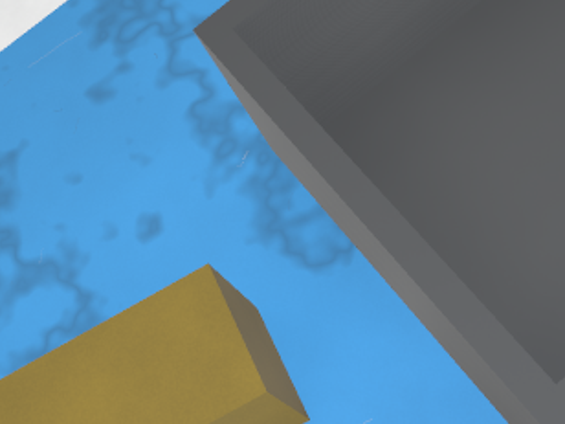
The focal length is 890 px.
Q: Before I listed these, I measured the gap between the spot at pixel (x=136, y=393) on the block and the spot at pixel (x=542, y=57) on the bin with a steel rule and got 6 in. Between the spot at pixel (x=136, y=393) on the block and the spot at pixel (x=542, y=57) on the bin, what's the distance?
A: 6 in
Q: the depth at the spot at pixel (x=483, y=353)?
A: 6.8 in
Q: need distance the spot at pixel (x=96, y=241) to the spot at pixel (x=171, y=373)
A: 3.2 in
